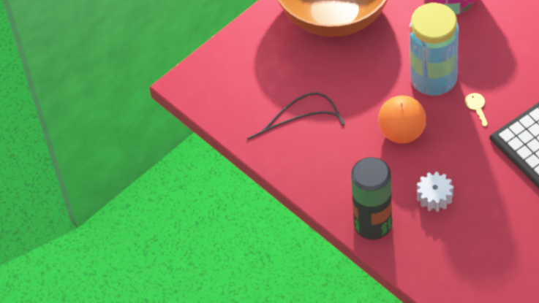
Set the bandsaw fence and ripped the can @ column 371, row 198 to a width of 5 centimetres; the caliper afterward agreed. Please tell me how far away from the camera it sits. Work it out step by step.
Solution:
Actual size = 5.0 cm, as given
Endpoints: (352, 198), (391, 197)
Size in pixels = sqrt((391 - 352)^2 + (198 - 197)^2) = 39 px
Focal length ≈ 1740 px
Distance = focal length * actual size / size in pixels = 1740 * 5.0 / 39 = 223.1 cm
